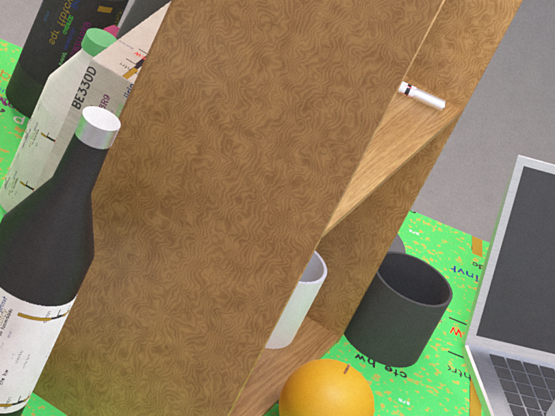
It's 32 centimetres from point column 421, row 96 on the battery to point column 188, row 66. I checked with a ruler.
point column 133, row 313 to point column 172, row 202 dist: 11 centimetres
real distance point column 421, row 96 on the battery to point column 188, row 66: 32 centimetres
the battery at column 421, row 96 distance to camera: 201 centimetres
